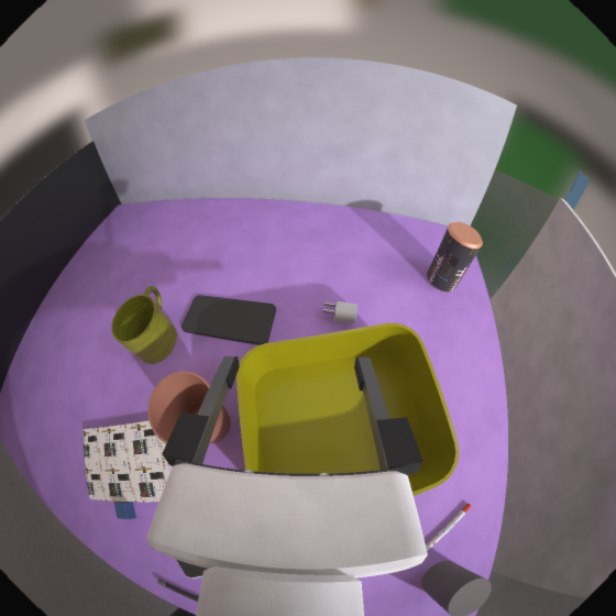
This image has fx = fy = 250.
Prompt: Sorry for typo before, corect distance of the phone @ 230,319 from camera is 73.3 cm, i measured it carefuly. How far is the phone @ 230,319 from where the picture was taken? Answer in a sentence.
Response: The depth is 73.3 cm.

